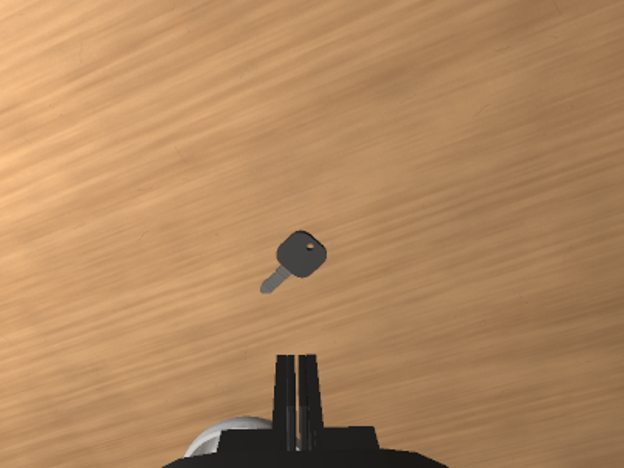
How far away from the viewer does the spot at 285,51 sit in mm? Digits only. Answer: 234
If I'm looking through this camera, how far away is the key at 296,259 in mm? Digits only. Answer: 277
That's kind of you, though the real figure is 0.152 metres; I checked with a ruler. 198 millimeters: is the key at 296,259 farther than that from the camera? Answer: No
